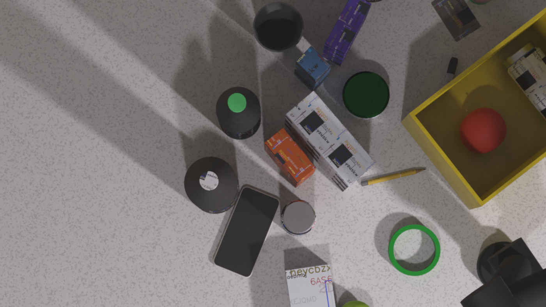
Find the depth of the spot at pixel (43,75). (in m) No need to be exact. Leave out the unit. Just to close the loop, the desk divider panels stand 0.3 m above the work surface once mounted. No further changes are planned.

3

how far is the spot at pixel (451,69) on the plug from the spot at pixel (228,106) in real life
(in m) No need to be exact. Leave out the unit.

0.5

